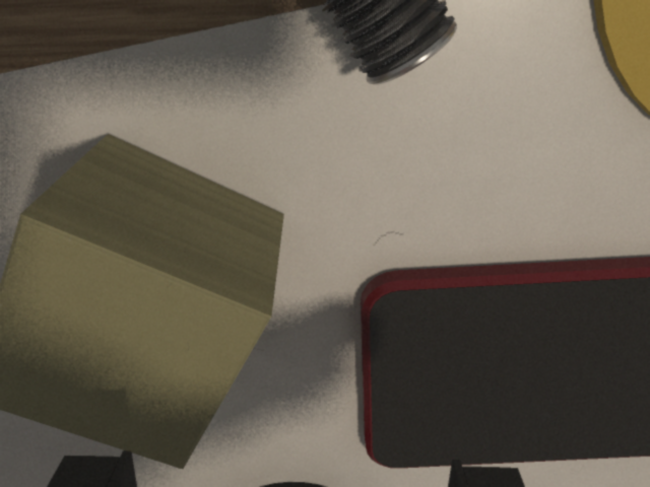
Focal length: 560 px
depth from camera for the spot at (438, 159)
133 millimetres.
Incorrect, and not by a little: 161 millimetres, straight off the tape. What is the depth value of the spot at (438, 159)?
161 millimetres.
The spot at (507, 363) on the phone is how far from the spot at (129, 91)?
143 millimetres.
